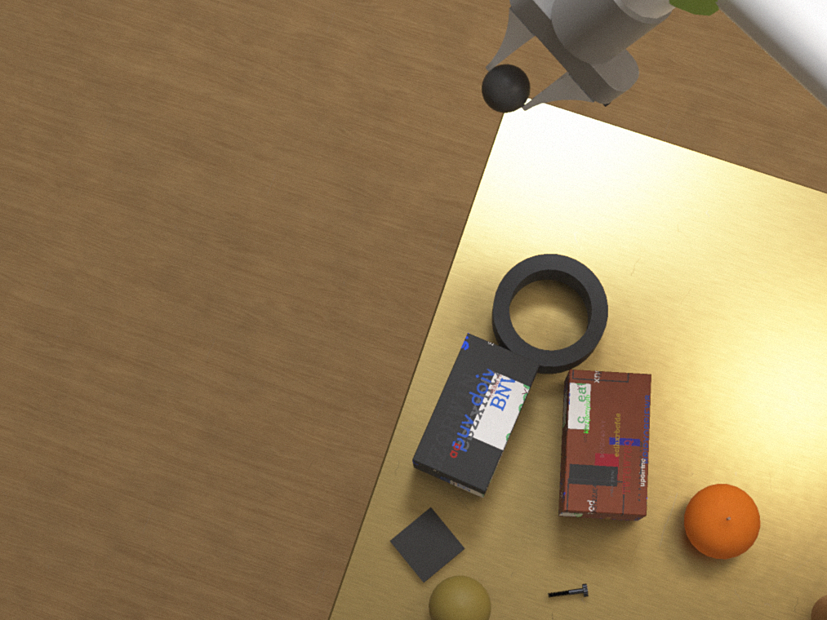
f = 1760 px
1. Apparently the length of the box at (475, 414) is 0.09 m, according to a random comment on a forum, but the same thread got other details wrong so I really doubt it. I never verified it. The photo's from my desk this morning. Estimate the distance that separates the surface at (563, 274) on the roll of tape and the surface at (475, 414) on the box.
0.17 m
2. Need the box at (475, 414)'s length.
0.13 m
